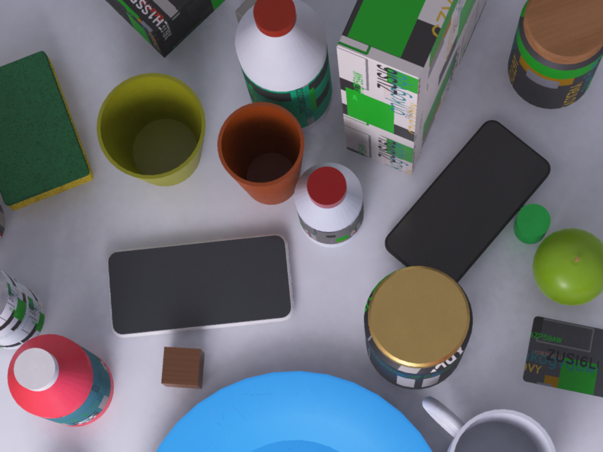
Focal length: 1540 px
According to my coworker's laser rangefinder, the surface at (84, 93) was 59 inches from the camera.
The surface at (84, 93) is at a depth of 59 inches.
